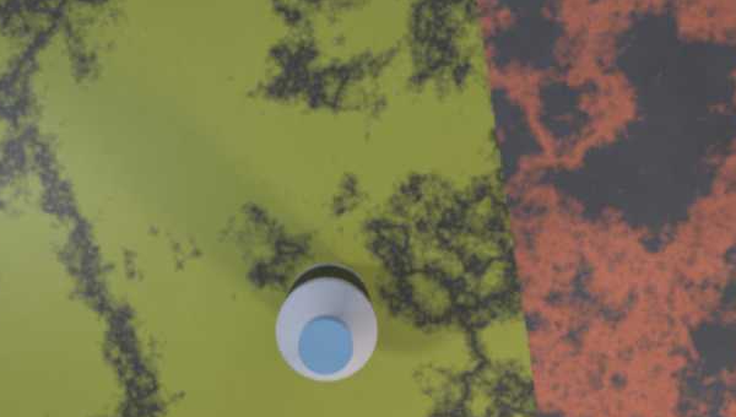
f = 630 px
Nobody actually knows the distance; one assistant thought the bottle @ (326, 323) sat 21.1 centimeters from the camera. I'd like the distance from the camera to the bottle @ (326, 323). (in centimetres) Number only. 33.5
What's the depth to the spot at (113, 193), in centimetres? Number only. 45.1
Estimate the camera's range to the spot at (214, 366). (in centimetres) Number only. 45.9
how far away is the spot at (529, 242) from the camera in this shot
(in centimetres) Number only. 46.8
